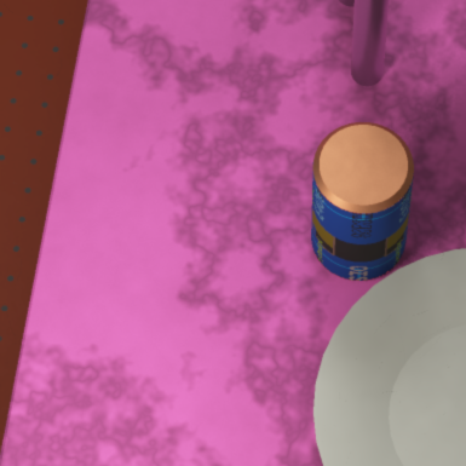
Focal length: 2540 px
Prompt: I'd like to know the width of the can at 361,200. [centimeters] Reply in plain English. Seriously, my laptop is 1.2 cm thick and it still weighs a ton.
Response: 6 cm, roughly.

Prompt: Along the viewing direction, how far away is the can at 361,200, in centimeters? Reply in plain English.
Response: Close to 165 cm.

